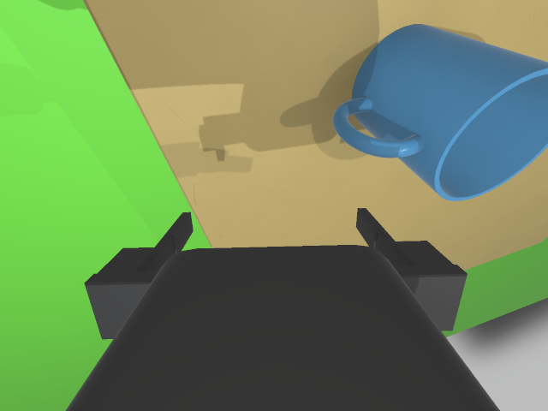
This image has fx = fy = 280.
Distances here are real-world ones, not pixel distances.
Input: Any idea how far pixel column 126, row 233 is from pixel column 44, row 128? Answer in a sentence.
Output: My estimate is 46.1 cm.
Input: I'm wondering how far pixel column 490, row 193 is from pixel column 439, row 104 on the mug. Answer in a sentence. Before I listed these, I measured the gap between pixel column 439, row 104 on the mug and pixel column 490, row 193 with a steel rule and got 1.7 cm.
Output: About 31.5 cm, going by the photo. Is 1.7 cm a typo?
